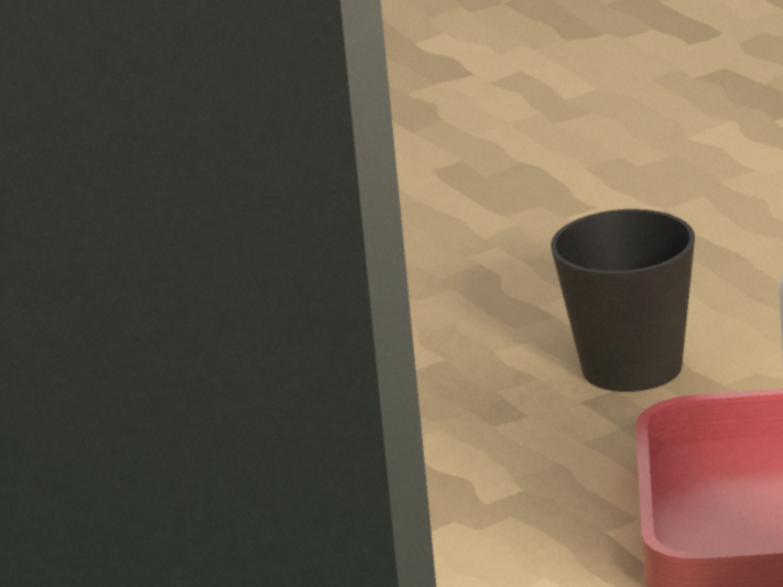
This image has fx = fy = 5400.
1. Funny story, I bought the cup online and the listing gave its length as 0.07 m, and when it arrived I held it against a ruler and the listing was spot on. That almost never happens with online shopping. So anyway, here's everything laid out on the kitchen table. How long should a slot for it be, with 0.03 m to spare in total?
That would be 0.1 m.
